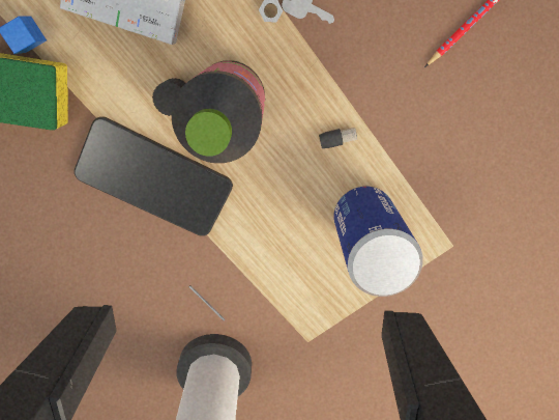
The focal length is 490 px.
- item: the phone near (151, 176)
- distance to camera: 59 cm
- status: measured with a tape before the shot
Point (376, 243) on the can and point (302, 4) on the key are 26.7 cm apart.
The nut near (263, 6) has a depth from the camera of 52 cm.
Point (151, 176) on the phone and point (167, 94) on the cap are 10.8 cm apart.
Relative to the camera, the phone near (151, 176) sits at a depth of 59 cm.
